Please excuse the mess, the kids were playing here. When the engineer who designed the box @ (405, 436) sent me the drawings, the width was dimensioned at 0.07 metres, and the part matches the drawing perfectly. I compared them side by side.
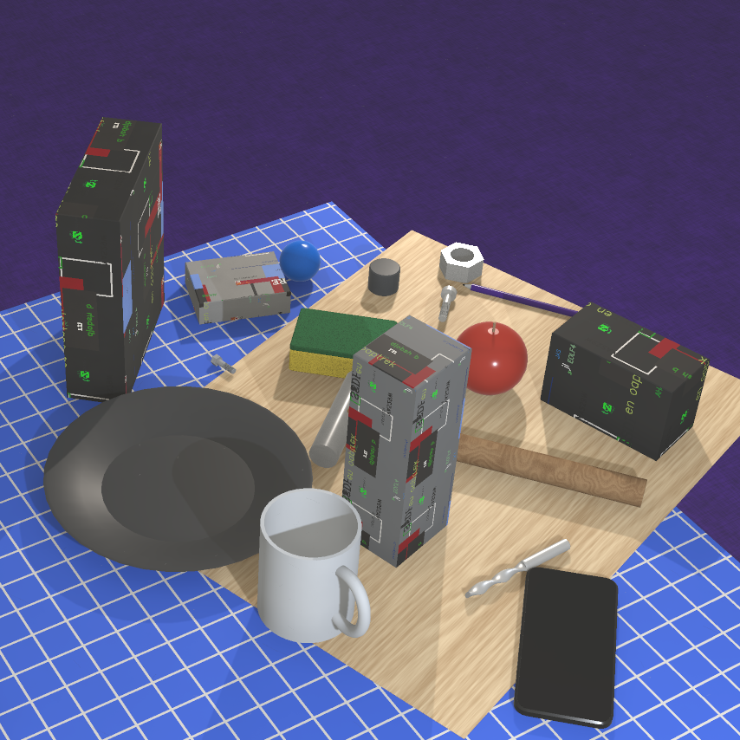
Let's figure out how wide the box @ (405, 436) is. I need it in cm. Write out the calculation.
Actual span ≈ 7.0 cm, as given
Answer: 7.0 cm
